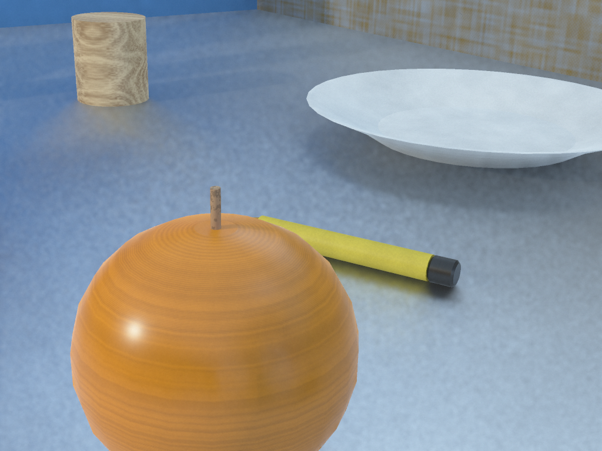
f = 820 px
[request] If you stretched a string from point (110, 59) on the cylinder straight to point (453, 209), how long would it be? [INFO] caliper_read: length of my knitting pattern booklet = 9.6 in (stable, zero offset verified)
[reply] 10.9 in
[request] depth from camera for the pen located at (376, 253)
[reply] 12.9 in
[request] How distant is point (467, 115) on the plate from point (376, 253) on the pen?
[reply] 10.1 in
